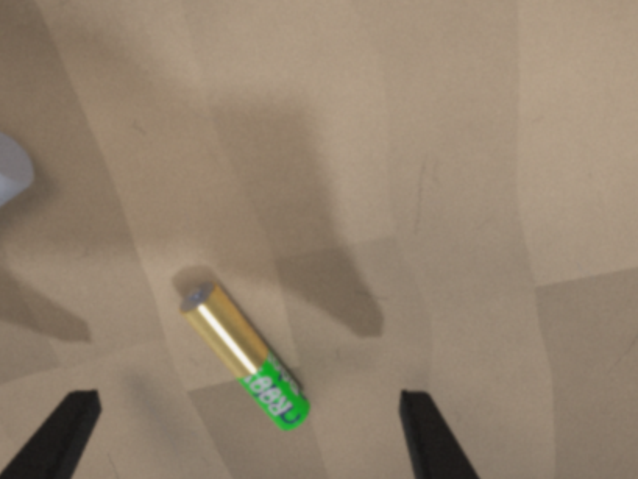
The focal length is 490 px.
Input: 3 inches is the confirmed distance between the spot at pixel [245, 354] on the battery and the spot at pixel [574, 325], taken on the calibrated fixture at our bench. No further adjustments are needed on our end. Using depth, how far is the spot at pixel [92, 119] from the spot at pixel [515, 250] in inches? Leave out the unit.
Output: 3.5
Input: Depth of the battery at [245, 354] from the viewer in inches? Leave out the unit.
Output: 4.2
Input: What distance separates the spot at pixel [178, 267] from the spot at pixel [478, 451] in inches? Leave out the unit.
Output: 3.7
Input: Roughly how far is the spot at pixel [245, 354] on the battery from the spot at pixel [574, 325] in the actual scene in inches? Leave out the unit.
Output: 3
